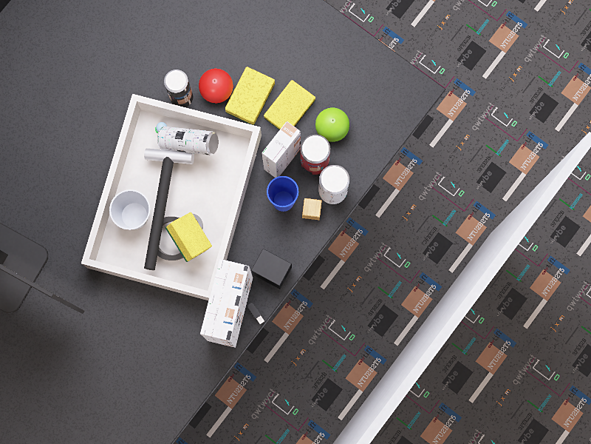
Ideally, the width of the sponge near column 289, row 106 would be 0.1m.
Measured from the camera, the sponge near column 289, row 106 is 2.67m away.
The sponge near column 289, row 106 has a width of 0.07m.
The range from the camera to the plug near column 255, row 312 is 2.6m.
